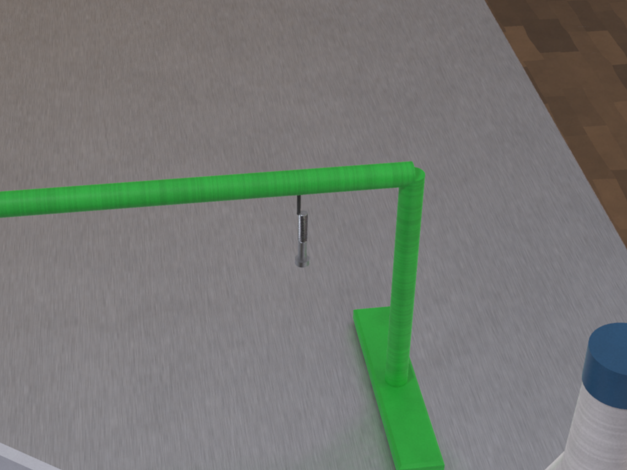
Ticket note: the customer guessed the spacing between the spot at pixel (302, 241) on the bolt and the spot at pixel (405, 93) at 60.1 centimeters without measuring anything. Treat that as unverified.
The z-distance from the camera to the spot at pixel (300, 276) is 98.9 centimeters.
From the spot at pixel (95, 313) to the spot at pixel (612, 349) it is 54.6 centimeters.
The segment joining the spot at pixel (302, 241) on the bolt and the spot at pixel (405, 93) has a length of 45.6 centimeters.
